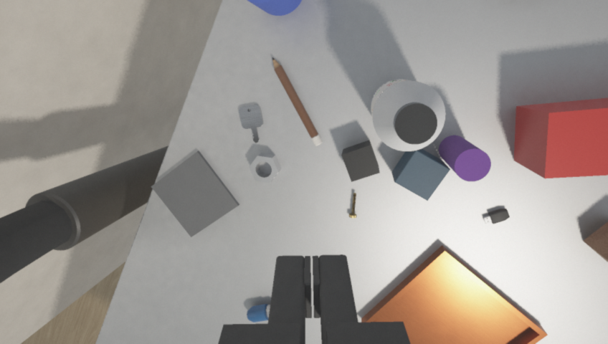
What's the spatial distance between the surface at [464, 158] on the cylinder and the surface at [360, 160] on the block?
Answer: Around 106 mm.
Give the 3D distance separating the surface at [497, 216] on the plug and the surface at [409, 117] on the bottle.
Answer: Around 226 mm.
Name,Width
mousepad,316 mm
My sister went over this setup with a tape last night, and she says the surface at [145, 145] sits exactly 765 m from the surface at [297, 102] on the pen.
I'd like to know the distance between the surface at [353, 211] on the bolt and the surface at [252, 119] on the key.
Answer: Around 167 mm.
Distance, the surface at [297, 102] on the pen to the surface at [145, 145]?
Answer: That 765 m doesn't fit this picture. I'd estimate 765 mm.
